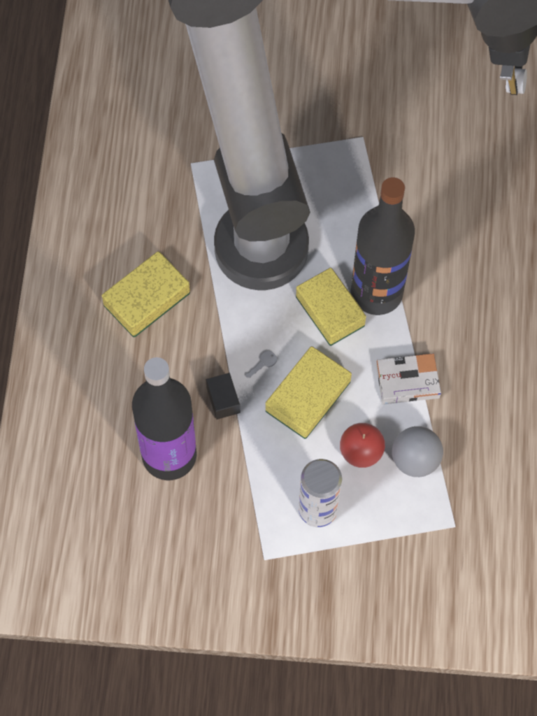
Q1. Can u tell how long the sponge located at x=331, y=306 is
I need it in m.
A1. 0.1 metres.

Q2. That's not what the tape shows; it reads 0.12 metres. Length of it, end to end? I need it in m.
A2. 0.12 metres.

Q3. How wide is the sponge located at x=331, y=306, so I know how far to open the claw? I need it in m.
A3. 0.08 metres.

